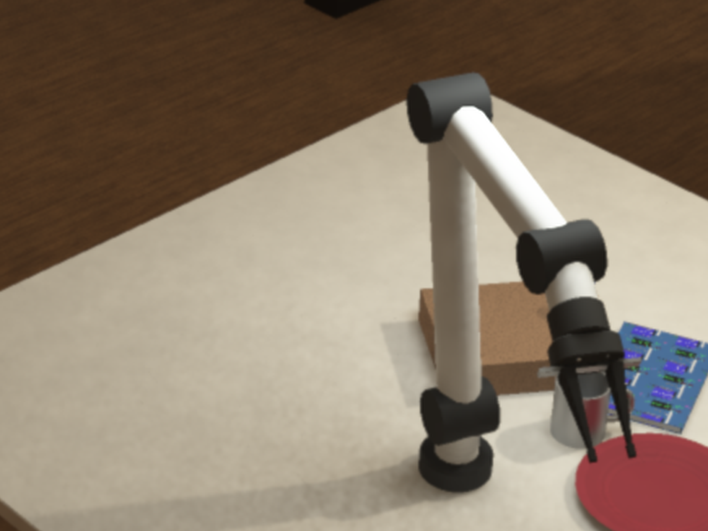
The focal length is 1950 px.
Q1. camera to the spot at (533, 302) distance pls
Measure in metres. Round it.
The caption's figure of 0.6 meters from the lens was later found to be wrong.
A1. 2.8 meters.

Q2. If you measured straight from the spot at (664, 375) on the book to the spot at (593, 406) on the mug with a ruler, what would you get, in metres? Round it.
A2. 0.2 meters.

